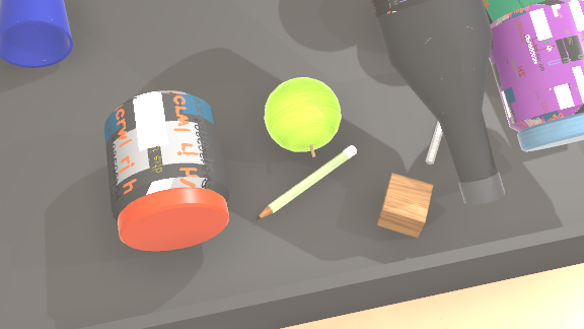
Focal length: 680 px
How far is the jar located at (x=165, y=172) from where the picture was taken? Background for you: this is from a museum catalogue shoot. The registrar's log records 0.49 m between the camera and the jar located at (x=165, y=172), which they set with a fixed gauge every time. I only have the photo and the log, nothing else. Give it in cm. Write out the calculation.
Distance = 49.0 cm (from the question)
Answer: 49.0 cm
